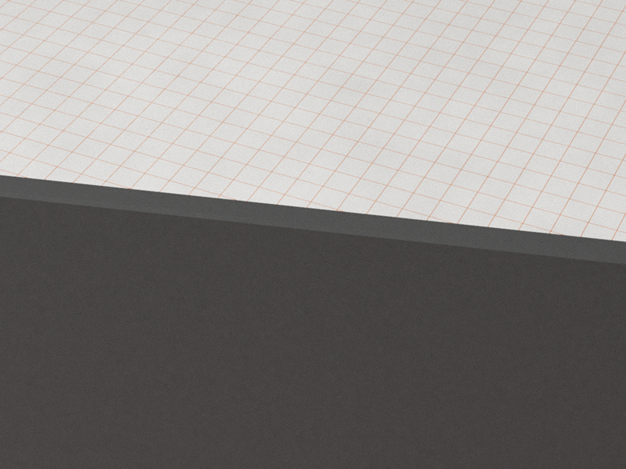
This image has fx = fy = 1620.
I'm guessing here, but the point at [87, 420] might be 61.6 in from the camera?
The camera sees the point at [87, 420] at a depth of 19 in.
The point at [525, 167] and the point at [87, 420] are 14.8 in apart.
